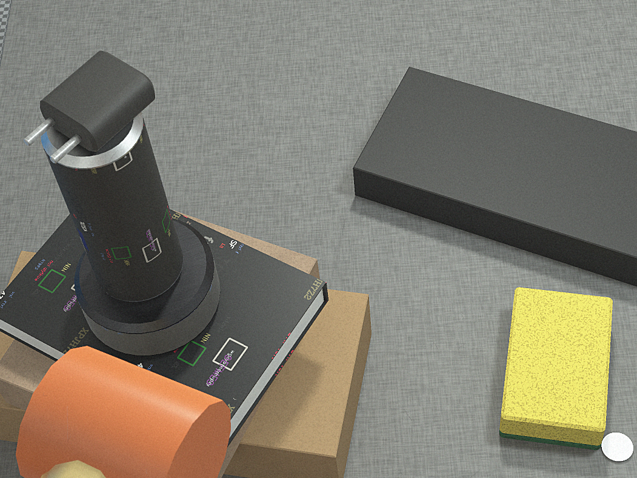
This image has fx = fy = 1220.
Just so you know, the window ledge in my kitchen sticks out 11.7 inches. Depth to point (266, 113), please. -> That's 39.1 inches.
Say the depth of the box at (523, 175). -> Roughly 35.2 inches from the viewpoint.
